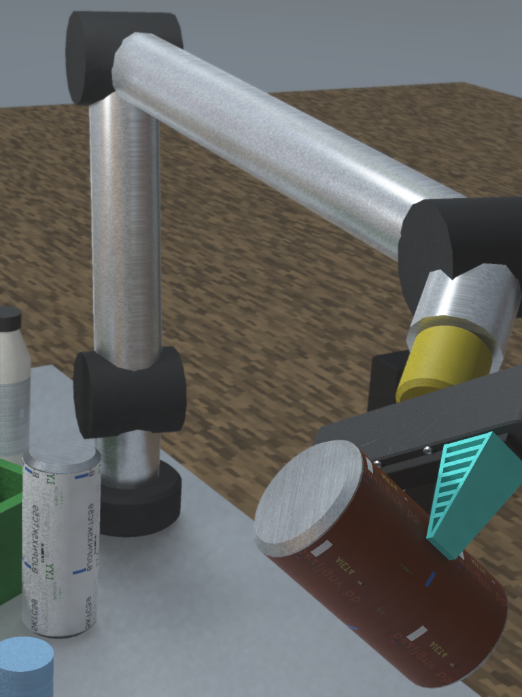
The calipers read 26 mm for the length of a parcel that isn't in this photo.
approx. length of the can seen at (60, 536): 140 mm.
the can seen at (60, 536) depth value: 964 mm.
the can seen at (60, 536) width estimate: 52 mm.
